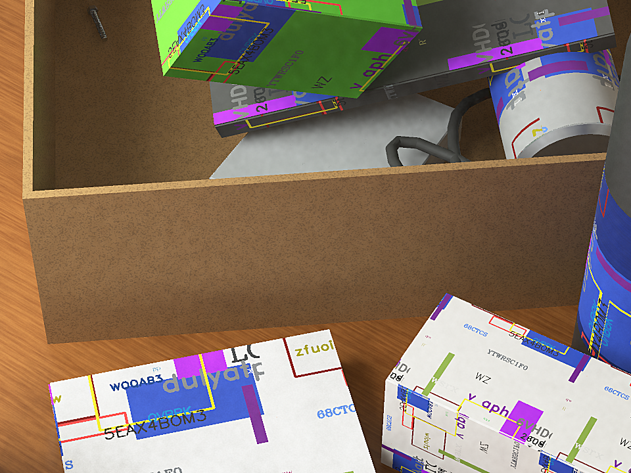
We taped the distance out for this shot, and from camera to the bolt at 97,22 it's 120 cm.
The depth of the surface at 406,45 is 106.5 cm.
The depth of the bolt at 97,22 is 120 cm.
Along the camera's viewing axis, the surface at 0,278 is 106.2 cm out.
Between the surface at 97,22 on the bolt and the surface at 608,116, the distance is 37 cm.
